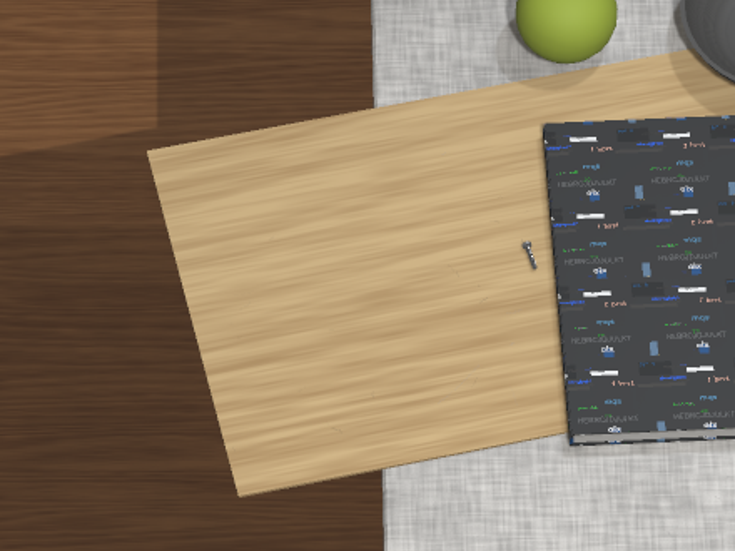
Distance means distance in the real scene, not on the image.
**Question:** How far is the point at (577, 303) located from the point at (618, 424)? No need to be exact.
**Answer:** About 0.1 meters

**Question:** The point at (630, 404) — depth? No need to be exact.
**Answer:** About 3.8 meters

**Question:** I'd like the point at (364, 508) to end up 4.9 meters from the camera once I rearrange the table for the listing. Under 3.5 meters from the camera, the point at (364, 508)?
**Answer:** No

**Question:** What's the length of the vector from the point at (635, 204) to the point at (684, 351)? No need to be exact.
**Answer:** About 0.1 meters

